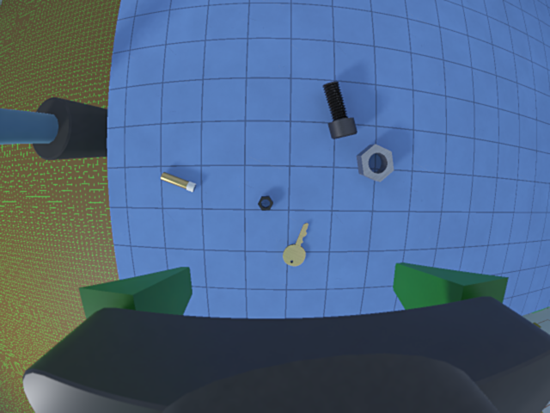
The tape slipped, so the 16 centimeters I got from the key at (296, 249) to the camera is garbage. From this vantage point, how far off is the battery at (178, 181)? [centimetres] I'd say 32 centimeters.
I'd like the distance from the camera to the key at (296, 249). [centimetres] Its depth is about 34.2 centimeters.
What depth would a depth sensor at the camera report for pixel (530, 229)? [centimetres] Somewhere near 34.6 centimeters.
